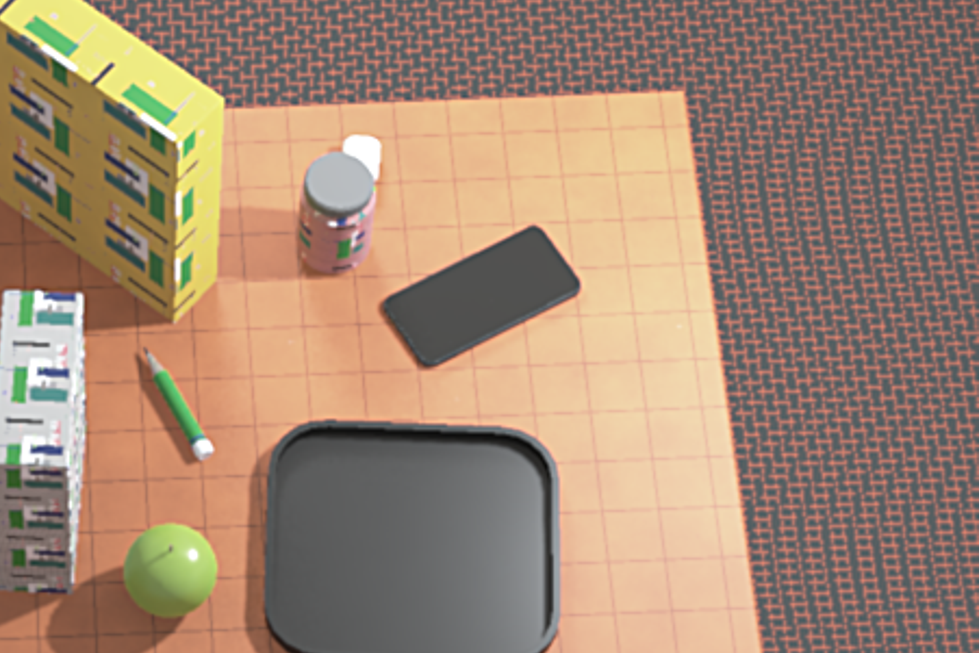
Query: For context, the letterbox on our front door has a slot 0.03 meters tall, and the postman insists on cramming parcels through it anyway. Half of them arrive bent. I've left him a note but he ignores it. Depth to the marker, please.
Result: 2.9 meters
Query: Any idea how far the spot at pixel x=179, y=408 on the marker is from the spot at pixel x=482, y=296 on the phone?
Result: 0.3 meters
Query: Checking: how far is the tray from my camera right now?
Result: 2.8 meters
